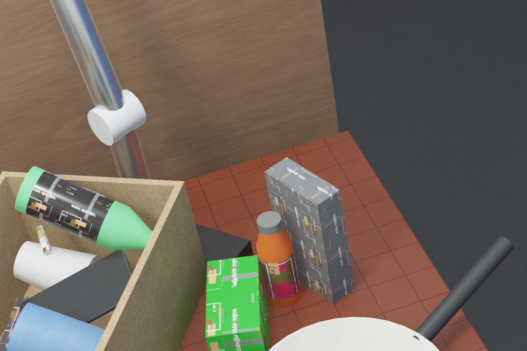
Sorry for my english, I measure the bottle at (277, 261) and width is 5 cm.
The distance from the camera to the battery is 159 cm.
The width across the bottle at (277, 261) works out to 5 cm.
